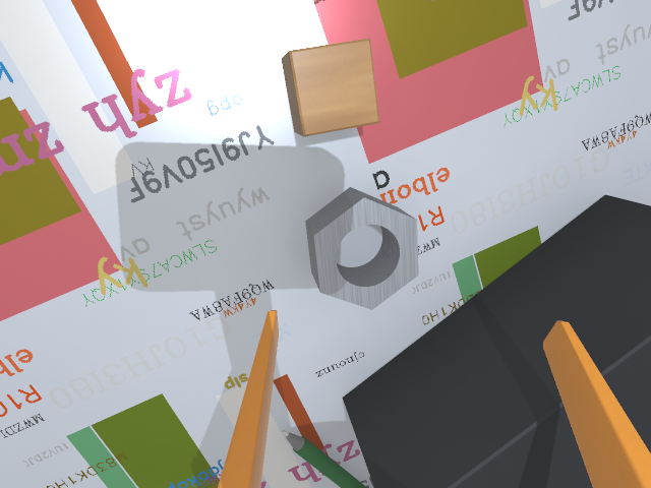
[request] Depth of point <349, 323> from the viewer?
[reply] ~189 millimeters
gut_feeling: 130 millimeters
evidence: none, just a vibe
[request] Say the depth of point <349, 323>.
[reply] ~189 millimeters
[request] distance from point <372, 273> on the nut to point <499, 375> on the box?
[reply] ~59 millimeters
